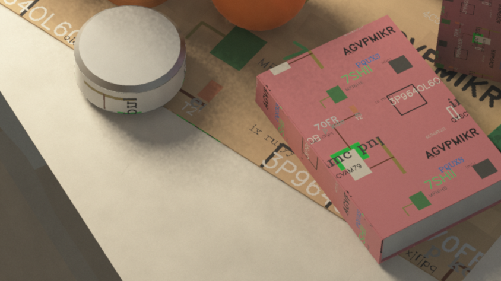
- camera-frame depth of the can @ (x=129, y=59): 1.92 m
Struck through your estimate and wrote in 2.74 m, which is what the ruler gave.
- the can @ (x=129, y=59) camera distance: 2.74 m
